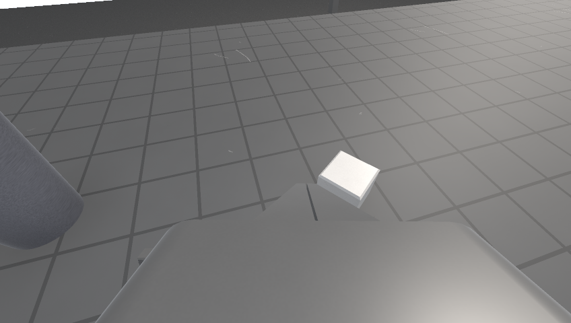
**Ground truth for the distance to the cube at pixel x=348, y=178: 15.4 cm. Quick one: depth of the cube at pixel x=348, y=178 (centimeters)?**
15.4

